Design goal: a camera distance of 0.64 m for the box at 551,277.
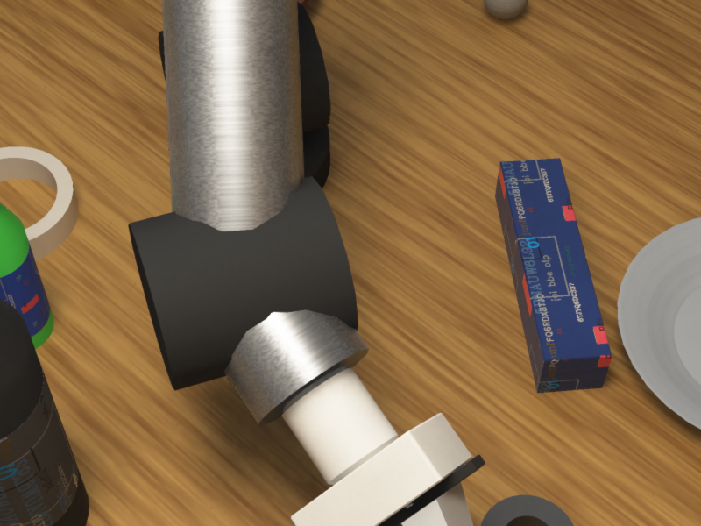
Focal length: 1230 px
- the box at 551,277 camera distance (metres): 0.85
